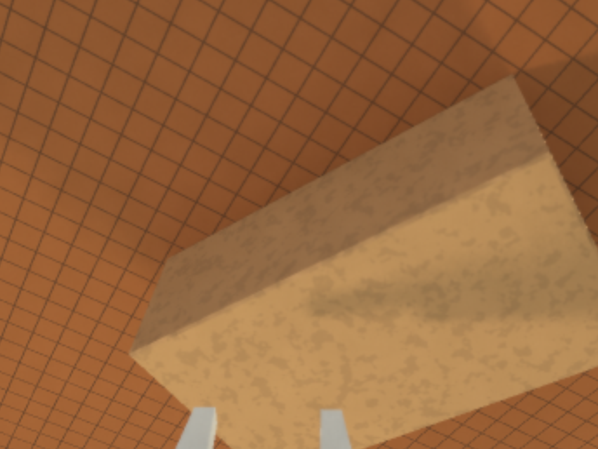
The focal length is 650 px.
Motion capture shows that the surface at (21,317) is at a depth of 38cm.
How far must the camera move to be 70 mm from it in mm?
310 mm

